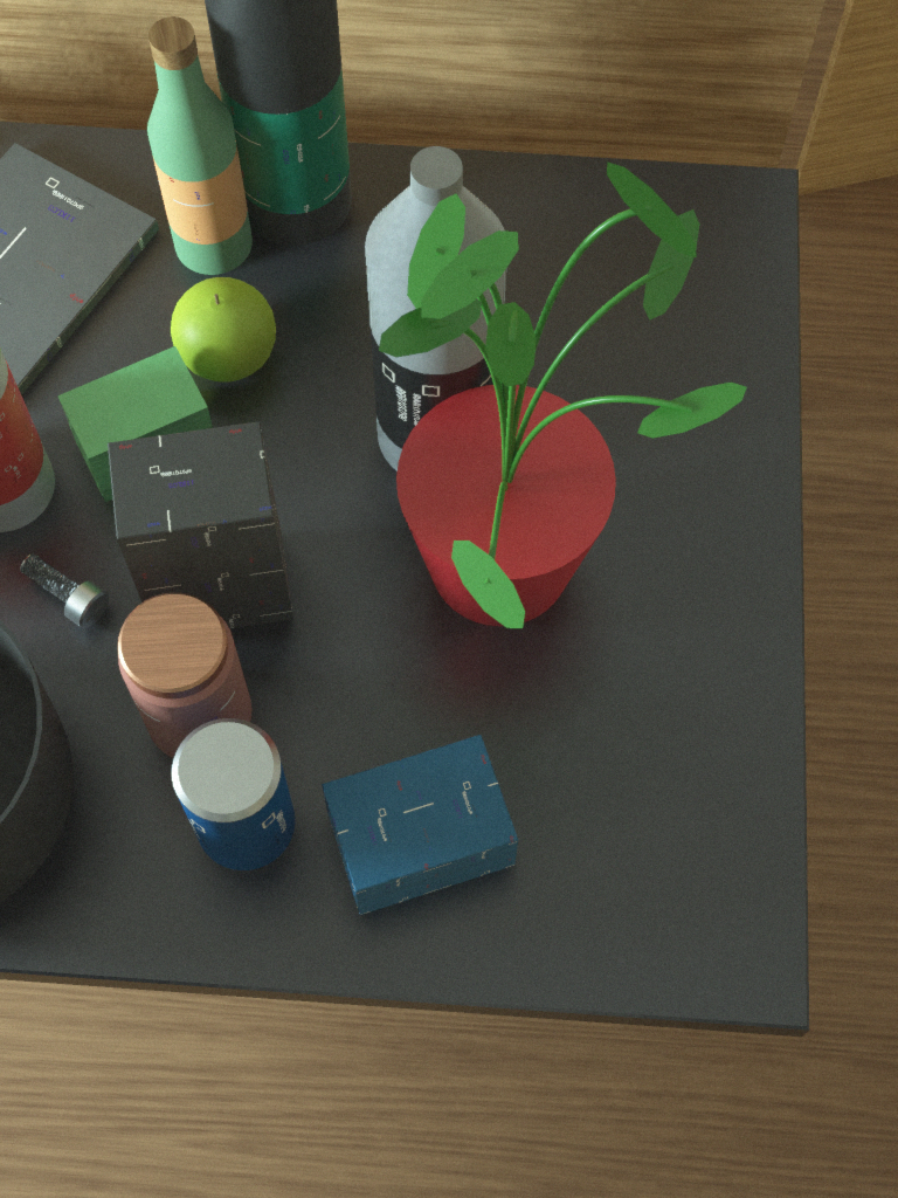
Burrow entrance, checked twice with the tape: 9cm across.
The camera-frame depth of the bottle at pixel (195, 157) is 121cm.
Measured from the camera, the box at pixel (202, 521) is 107cm away.
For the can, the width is 6cm.
